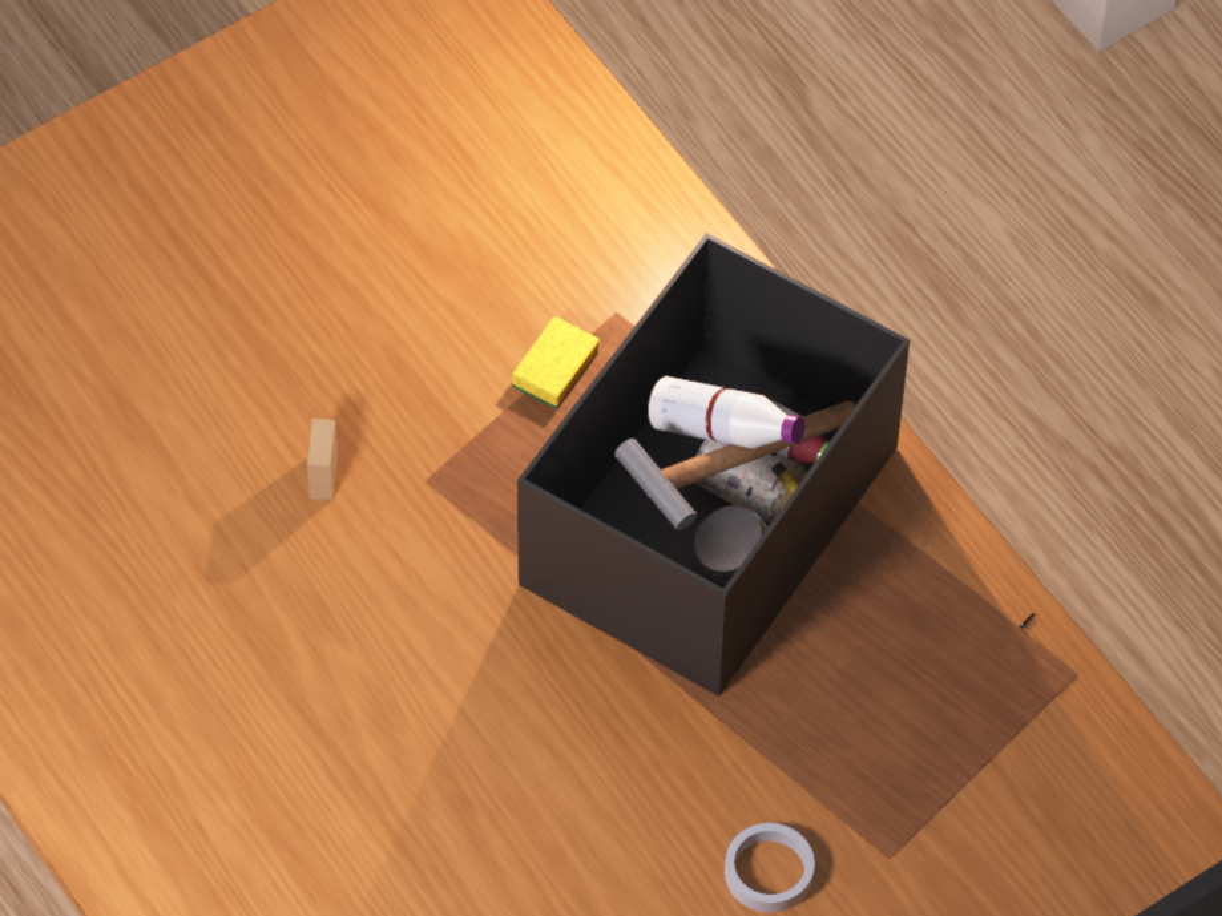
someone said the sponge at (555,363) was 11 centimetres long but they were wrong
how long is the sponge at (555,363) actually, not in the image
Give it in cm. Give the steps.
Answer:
Depth ~ 533.1 cm
Opposite edges: (531, 395), (579, 329)
Span in pixels = sqrt((579 - 531)**2 + (395 - 329)**2) = 82 px
Focal length ~ 4740 px
Real span = depth * span in pixels / focal length = 533.1 * 82 / 4740 = 9.2 cm
